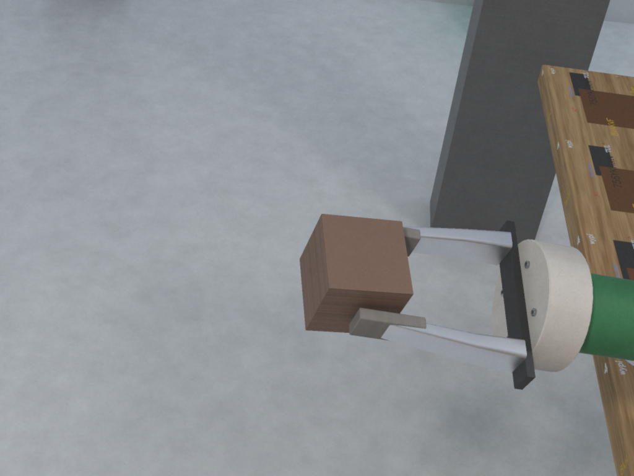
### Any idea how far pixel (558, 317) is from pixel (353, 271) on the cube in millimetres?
Close to 125 millimetres.

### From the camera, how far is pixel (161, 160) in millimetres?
It's about 2393 millimetres away.

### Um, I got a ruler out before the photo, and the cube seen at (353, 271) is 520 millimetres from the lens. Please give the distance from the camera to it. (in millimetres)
Depth: 520 millimetres.

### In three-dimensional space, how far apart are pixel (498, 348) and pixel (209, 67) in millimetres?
I get 2303 millimetres.

